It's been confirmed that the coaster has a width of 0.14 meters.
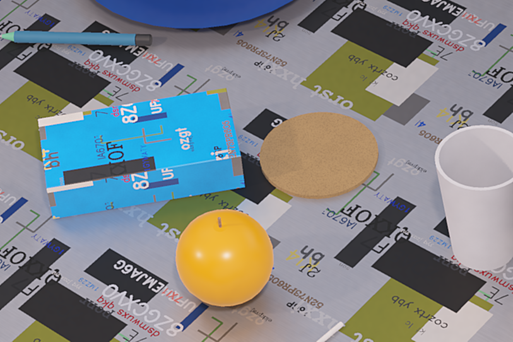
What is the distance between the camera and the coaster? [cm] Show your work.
True span: about 14.0 cm (given)
Opposite edges: (259, 155), (378, 155)
Span in the image = 378 - 259 = 119 px
Focal length: about 2350 px
Depth = focal length * true span / span in the image = 2350 * 14.0 / 119 = 276.5 cm
